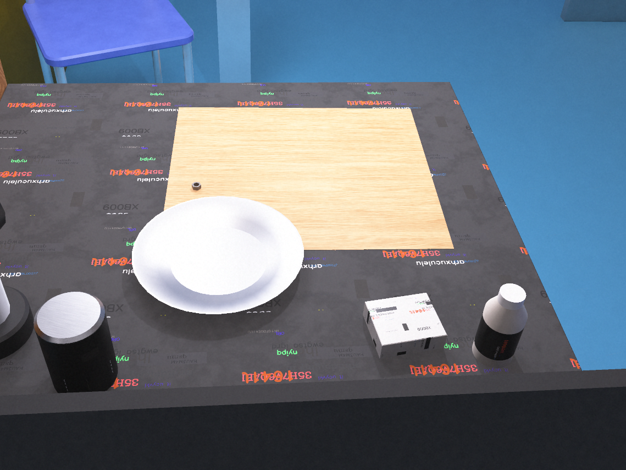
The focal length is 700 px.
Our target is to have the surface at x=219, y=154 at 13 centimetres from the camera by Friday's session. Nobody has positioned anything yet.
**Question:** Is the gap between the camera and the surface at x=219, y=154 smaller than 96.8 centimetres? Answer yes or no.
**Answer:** No.

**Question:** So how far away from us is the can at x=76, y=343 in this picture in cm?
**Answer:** 72.5 centimetres.

